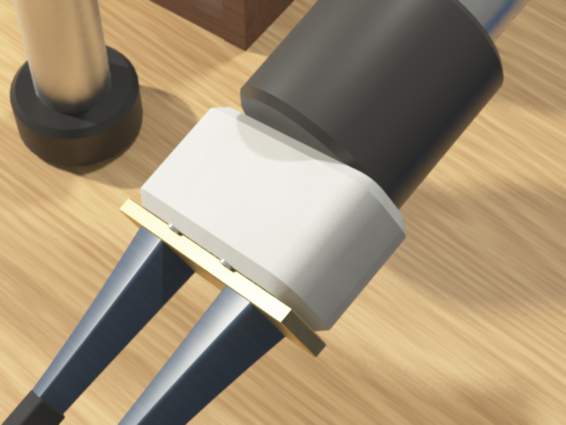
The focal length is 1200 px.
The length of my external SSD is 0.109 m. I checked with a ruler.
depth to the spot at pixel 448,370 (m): 0.663
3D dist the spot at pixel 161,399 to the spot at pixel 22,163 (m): 0.391
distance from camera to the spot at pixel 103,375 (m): 0.66
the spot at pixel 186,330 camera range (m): 0.677
